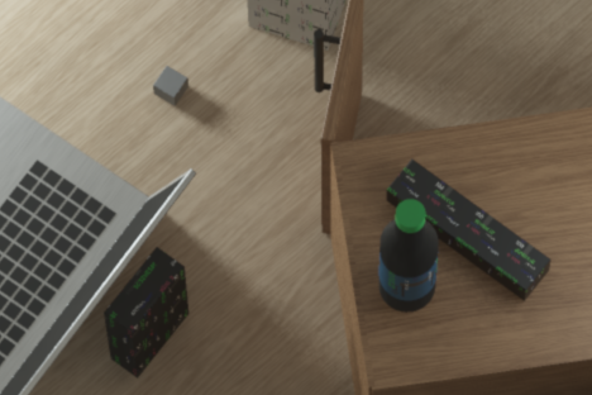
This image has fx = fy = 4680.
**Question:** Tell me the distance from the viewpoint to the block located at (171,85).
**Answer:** The range from the camera to the block located at (171,85) is 5.3 m.

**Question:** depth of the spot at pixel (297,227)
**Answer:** The depth at the spot at pixel (297,227) is 5.28 m.

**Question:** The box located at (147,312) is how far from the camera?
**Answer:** In camera coordinates, the box located at (147,312) has a depth of 5.07 m.

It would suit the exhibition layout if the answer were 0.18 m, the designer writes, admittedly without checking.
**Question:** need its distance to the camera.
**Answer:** The box located at (147,312) is at a depth of 5.07 m.

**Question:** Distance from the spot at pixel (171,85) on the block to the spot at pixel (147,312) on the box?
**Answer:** As the crow flies, the spot at pixel (147,312) on the box to the spot at pixel (171,85) on the block is 0.34 m.

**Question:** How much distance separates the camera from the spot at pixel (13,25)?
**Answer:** The camera is separated from the spot at pixel (13,25) by 5.36 m.

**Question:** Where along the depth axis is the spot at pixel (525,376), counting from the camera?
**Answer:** Relative to the camera, the spot at pixel (525,376) sits at a depth of 4.92 m.

